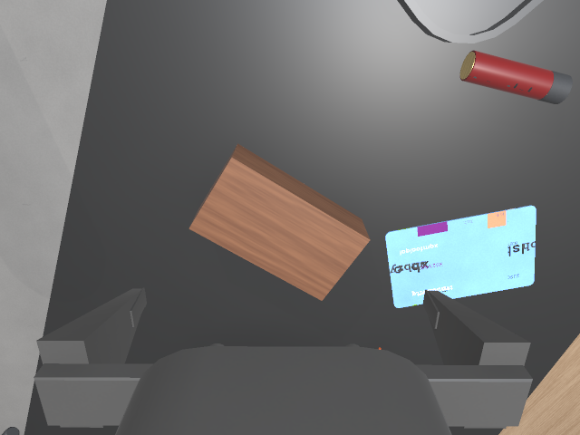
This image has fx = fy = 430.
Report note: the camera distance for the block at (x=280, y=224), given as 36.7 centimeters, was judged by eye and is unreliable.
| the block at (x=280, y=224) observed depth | 21.5 centimeters |
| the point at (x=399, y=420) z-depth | 8.3 centimeters |
